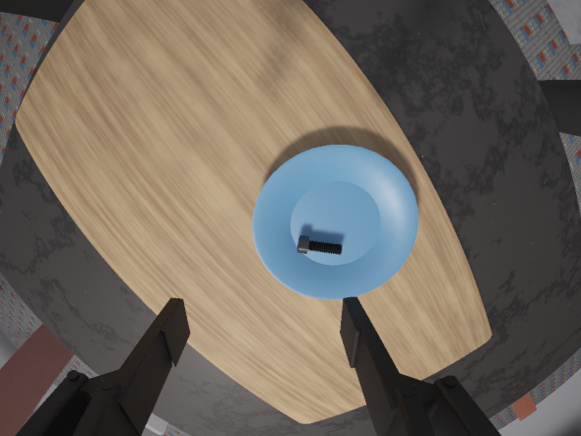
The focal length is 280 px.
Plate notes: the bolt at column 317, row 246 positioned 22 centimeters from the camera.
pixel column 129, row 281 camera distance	26 centimeters
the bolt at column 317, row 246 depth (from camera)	22 centimeters
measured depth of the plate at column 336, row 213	22 centimeters
